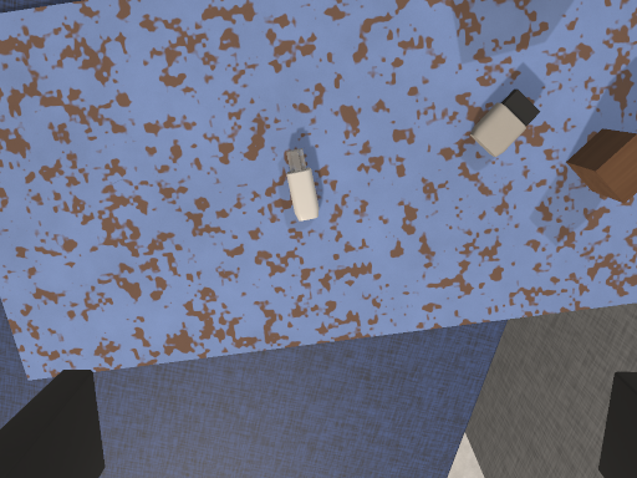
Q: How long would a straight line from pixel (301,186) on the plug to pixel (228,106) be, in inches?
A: 3 in
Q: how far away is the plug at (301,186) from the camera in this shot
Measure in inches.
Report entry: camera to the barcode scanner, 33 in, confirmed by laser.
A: 14.9 in
